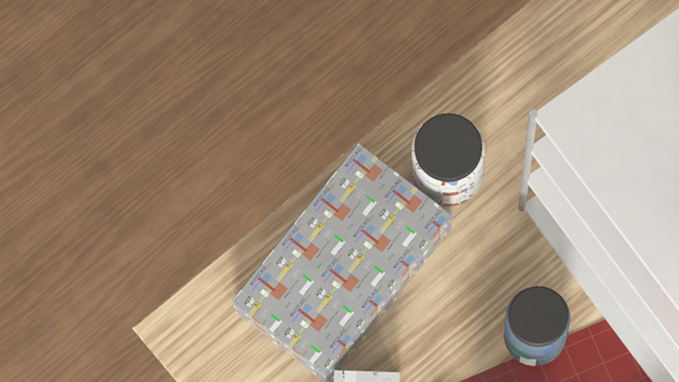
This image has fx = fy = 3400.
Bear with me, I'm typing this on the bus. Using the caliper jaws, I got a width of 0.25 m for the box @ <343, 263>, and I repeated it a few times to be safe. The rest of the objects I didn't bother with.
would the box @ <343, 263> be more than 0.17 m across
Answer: Yes.
